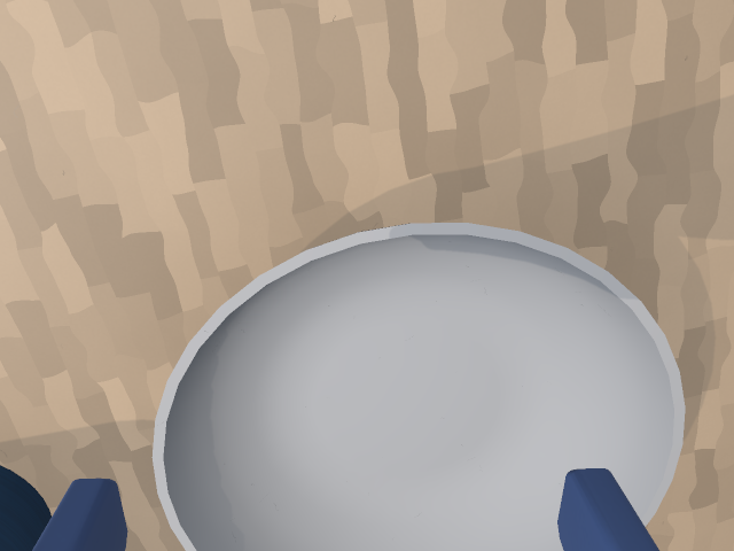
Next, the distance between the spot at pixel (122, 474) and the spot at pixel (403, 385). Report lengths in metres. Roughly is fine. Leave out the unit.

0.1

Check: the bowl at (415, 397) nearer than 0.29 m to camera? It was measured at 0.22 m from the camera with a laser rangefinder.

yes

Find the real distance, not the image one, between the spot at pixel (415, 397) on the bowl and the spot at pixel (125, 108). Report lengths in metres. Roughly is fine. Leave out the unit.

0.12

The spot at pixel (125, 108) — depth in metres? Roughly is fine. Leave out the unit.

0.18

